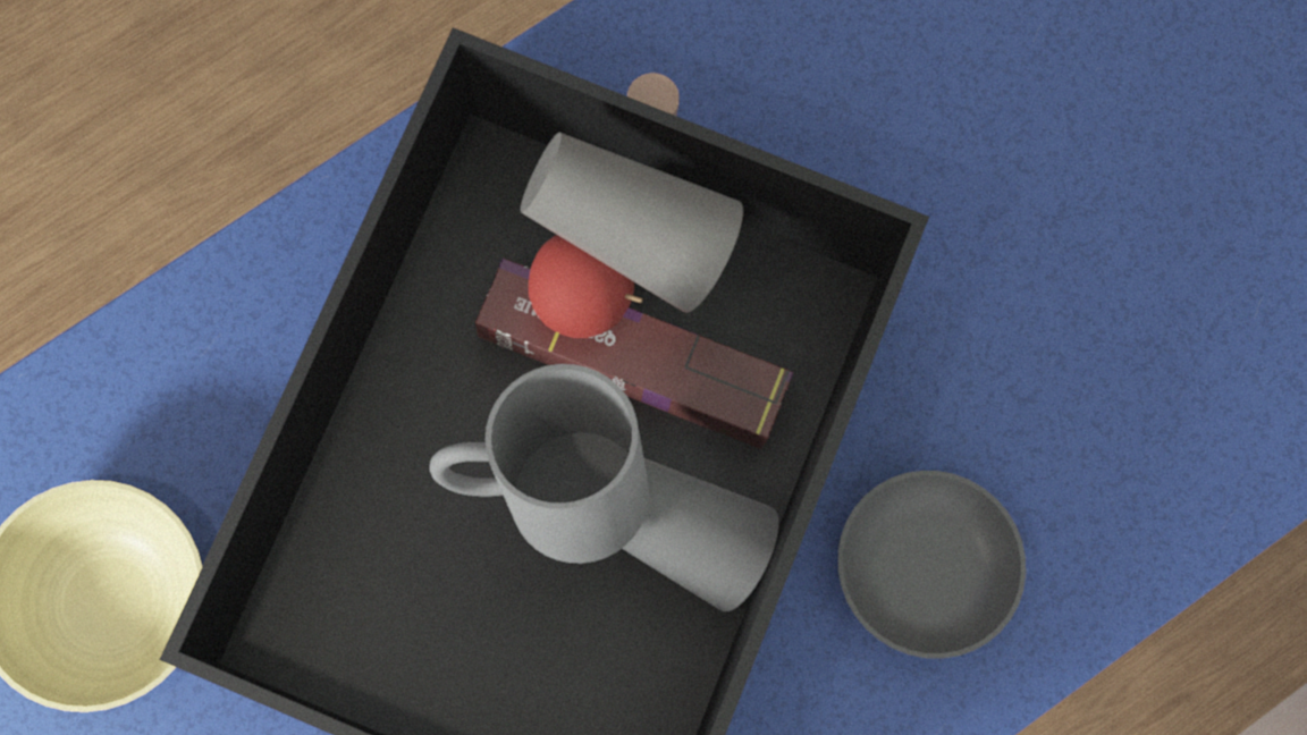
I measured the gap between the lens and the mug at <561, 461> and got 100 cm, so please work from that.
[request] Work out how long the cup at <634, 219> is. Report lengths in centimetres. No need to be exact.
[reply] around 12 cm
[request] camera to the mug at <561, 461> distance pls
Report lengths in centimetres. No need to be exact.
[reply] 100 cm
